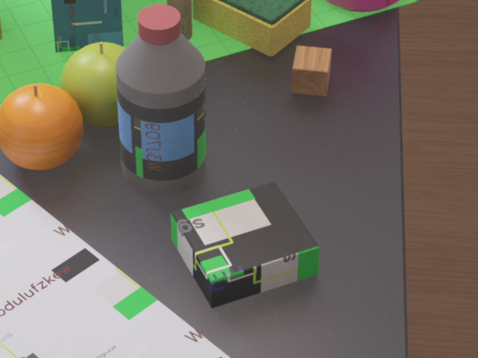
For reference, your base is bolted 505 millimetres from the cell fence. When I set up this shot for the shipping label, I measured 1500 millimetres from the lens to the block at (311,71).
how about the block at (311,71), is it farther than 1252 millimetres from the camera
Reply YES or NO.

YES

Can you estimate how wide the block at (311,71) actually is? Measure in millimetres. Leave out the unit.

39

